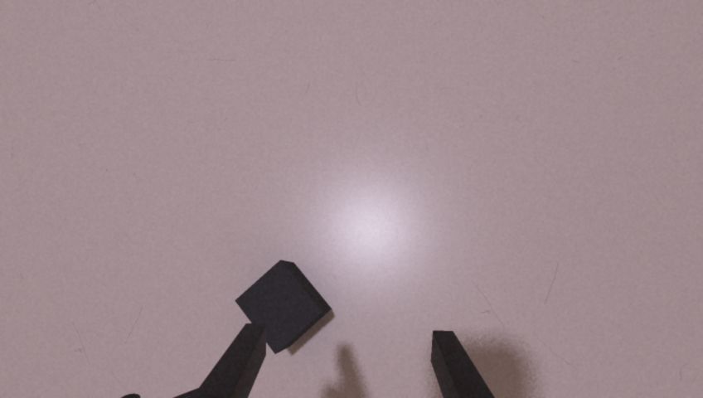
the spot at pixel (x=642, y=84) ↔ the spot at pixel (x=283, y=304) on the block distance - 0.265 meters
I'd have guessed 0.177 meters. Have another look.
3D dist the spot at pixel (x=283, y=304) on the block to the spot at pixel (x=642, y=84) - 0.265 meters
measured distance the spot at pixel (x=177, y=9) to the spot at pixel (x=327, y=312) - 0.262 meters
